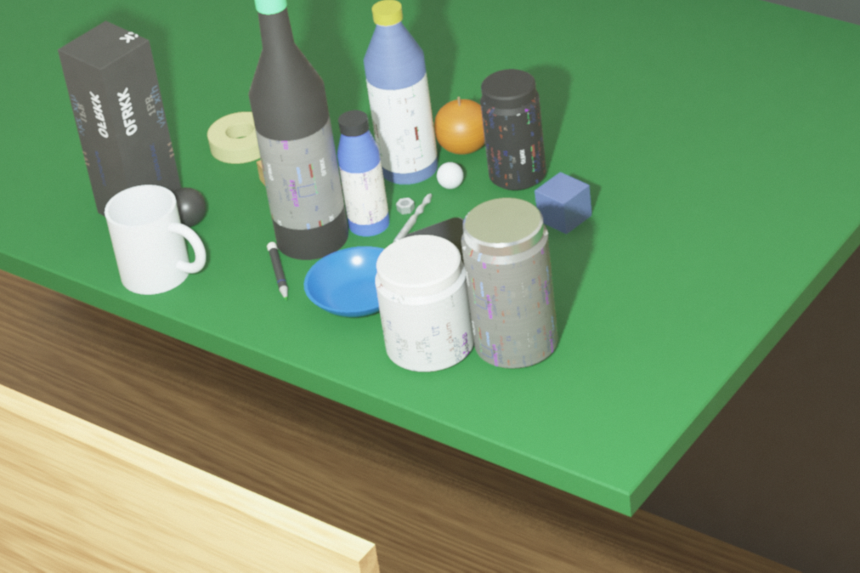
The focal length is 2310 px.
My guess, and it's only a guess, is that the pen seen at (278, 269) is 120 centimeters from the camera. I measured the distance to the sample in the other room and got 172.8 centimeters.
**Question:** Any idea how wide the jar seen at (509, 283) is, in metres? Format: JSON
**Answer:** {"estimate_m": 0.08}

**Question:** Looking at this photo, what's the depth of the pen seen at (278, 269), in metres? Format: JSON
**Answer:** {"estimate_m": 2.36}

